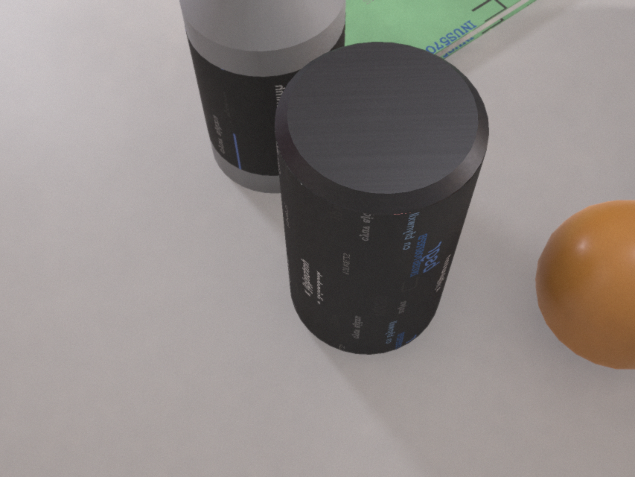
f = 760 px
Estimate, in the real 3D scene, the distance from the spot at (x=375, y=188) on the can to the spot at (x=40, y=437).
My estimate is 0.182 m.
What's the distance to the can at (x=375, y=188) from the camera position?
It's 0.219 m away.
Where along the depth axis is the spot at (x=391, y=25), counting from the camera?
0.402 m, roughly.
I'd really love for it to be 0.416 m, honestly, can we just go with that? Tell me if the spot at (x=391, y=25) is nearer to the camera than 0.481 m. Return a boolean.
True
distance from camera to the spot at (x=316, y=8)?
It's roughly 0.28 m from the lens.
